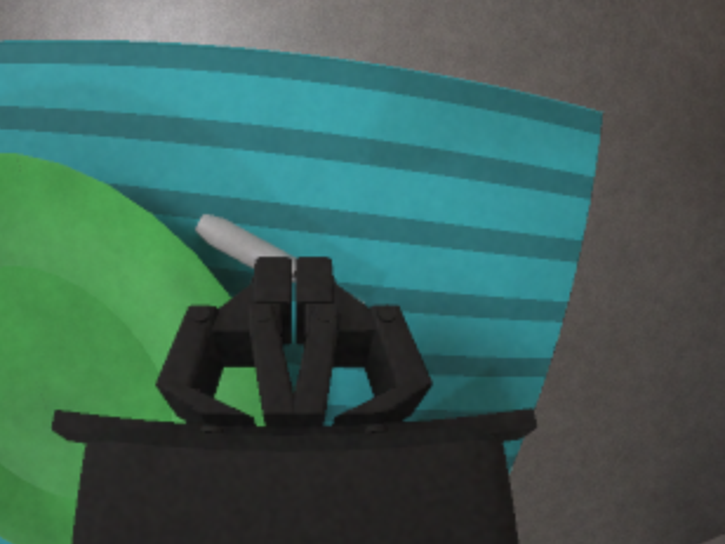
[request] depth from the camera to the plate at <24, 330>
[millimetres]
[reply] Roughly 163 mm.
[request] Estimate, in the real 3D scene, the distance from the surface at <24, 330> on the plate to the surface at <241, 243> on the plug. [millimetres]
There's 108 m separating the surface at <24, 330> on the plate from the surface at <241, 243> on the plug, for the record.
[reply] 108 m can't be right. It looks like about 108 mm.
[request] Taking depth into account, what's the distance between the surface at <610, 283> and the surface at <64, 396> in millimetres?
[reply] Close to 1386 mm.
